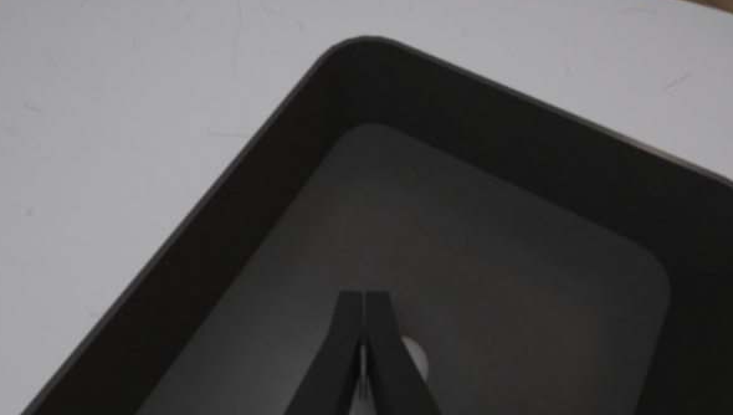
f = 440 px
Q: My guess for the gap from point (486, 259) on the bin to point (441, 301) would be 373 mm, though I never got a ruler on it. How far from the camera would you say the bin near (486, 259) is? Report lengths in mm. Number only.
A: 214
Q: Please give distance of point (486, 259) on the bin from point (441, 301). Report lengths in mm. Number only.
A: 31
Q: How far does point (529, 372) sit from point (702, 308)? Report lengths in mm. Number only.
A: 71
